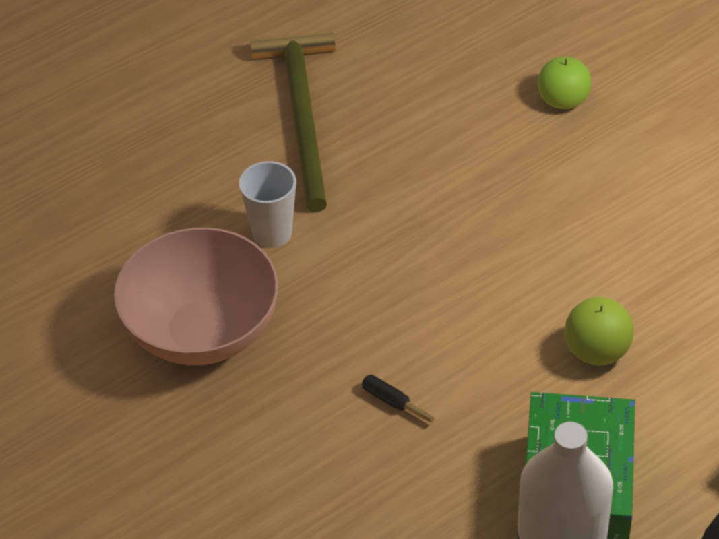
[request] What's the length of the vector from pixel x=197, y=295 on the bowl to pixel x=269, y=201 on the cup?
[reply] 0.5 feet.
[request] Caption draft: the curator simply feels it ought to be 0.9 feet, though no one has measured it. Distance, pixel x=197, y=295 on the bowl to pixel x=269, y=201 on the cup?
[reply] 0.5 feet.
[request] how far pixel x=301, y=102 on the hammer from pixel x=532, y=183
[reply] 1 foot.
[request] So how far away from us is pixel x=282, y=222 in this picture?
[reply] 7.8 feet.
